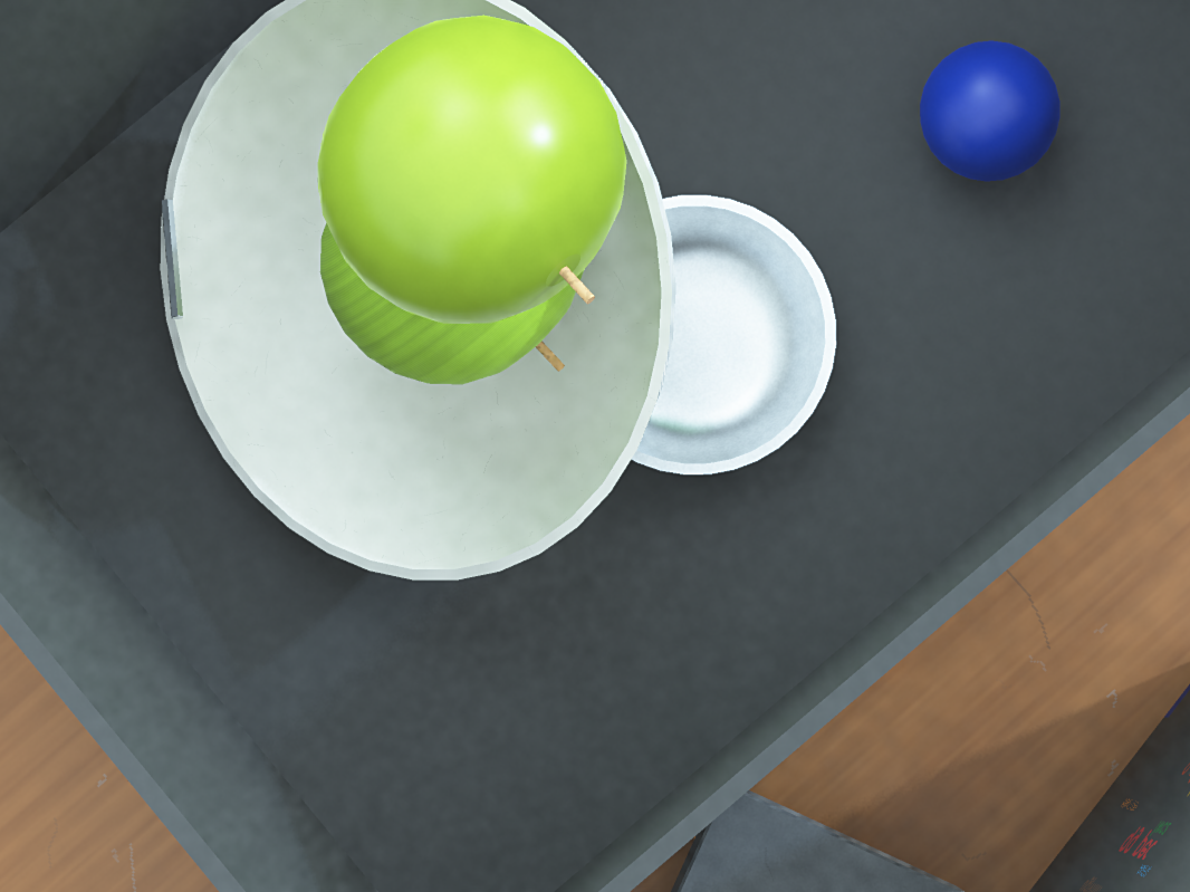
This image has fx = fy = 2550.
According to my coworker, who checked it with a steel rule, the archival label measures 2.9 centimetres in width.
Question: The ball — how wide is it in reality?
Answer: The width across the ball works out to 3.9 centimetres.

